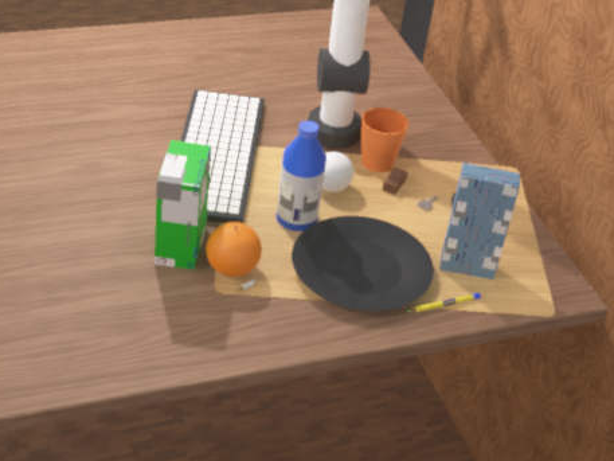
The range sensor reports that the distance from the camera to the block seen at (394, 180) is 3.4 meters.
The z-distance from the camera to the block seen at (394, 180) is 3.4 meters.
